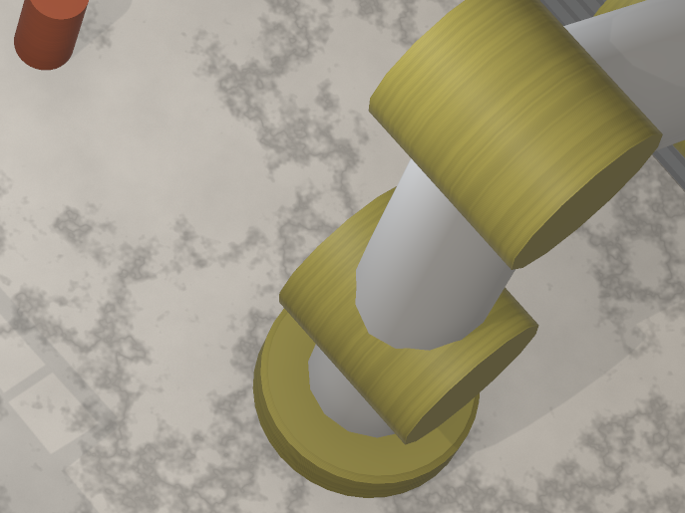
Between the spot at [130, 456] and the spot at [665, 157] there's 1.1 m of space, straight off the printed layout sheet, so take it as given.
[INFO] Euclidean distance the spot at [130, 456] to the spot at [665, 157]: 1.1 m
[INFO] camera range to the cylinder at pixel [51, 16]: 2.1 m
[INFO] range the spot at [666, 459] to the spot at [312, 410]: 0.2 m
